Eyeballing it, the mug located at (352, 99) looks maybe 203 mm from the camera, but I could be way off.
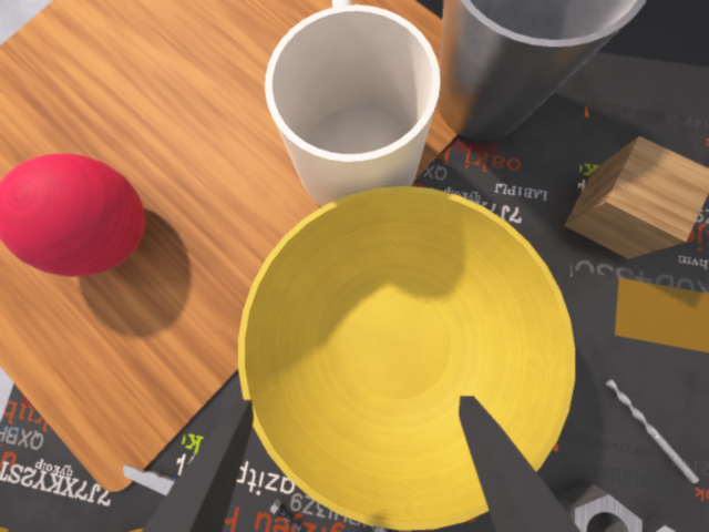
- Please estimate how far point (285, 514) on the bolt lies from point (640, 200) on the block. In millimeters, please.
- Around 249 mm
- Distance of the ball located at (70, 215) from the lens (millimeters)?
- Around 178 mm
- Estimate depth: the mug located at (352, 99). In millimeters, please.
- Around 236 mm
